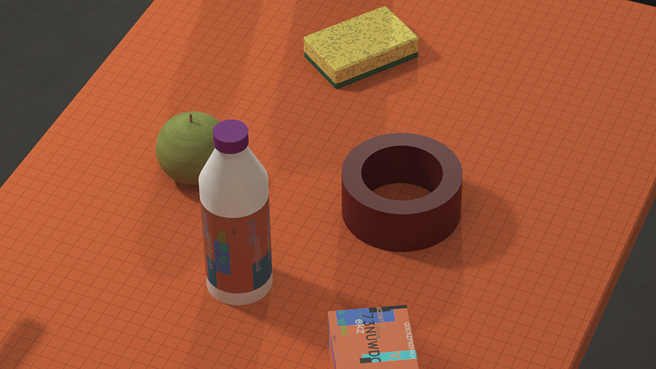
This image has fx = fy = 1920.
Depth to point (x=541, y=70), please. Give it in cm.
Estimated at 196 cm.
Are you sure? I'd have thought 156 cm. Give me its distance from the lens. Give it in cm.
196 cm from the camera.
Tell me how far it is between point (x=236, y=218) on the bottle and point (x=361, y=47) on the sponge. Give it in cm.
Approximately 36 cm.
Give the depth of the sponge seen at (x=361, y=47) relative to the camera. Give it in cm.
Depth: 195 cm.
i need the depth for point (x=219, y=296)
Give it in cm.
Its depth is about 172 cm.
